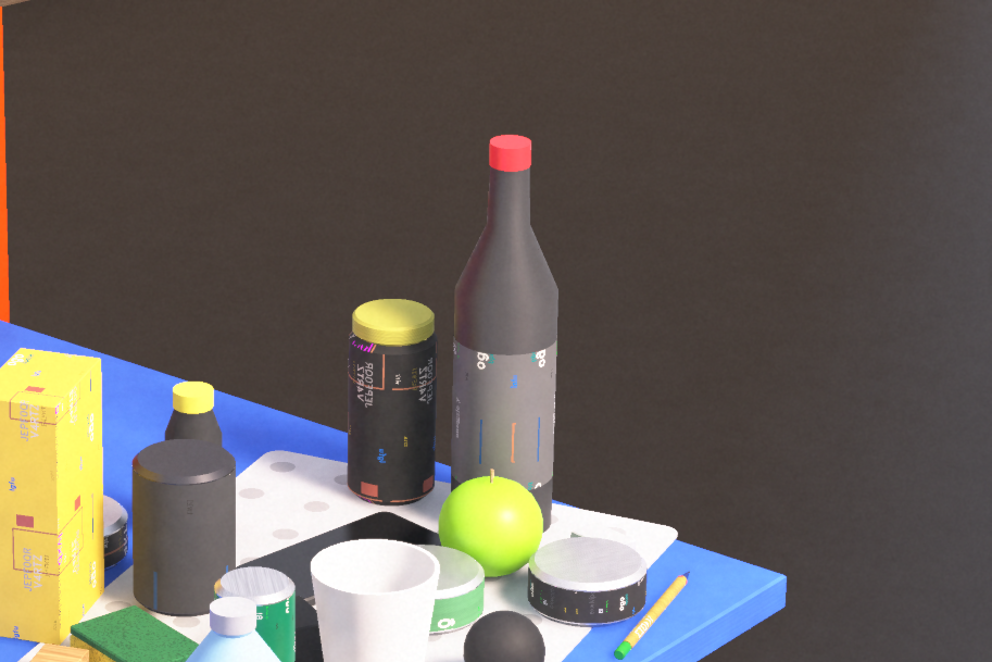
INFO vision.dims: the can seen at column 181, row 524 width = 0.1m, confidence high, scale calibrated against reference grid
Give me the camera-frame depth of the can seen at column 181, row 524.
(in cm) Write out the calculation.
Real size: about 10.0 cm (as stated)
Edge pixels: (133, 528), (235, 528)
Apparent size = 235 - 133 = 102 px
Focal length: about 4370 px
Depth = focal length * real size / apparent size = 4370 * 10.0 / 102 = 428.4 cm
